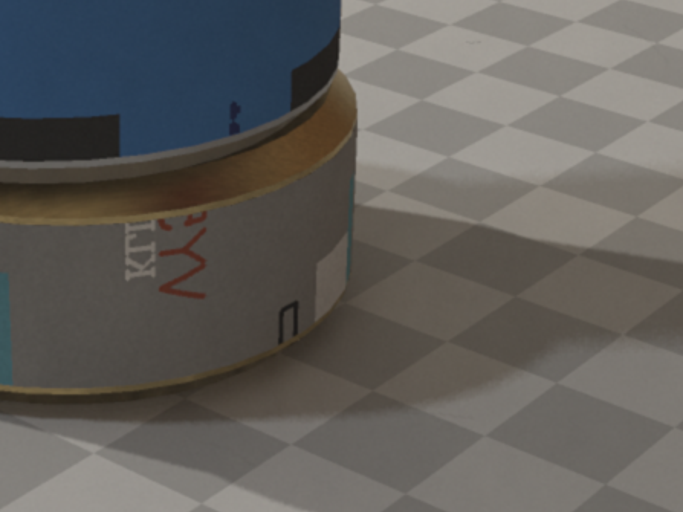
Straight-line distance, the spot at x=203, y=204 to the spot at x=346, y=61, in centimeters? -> I'd say 14 centimetres.
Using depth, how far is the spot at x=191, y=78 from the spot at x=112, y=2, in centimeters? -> roughly 1.6 centimetres
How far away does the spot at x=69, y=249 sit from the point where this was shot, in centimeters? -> I'd say 27.9 centimetres.
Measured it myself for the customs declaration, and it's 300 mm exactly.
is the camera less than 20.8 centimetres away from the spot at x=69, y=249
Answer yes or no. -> No.
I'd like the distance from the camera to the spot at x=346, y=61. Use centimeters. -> The depth is 44.9 centimetres.
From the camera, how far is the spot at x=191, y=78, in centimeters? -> Depth: 29.3 centimetres.
